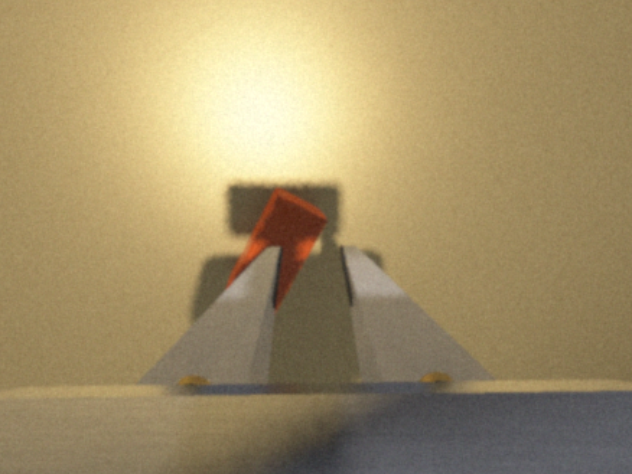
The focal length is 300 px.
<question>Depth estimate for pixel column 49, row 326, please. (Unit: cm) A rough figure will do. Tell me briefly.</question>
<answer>21 centimetres, roughly.</answer>
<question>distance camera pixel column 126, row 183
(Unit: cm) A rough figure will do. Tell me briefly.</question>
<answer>Roughly 19 centimetres.</answer>
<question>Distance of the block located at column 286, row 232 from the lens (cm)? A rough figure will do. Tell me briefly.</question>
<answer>About 17 centimetres.</answer>
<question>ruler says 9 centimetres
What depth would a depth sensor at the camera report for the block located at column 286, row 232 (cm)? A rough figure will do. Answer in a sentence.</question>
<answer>It's 9 centimetres away.</answer>
